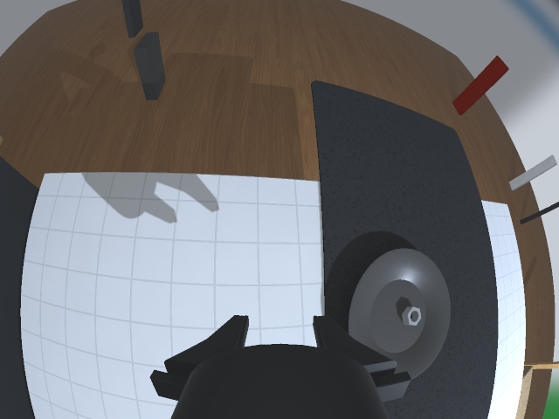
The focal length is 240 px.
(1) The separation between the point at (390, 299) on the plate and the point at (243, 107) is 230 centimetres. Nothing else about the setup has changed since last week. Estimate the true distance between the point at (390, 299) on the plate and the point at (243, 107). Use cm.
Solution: No need to estimate: it's 230 centimetres.
